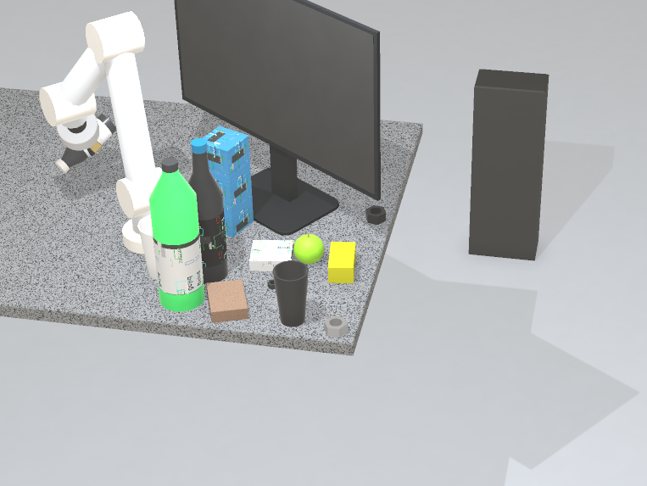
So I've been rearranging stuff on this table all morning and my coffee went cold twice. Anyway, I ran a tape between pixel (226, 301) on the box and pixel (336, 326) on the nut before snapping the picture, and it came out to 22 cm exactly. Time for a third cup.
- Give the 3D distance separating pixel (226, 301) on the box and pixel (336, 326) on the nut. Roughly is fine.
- 22 cm.
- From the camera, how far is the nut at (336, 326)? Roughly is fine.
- 294 cm.
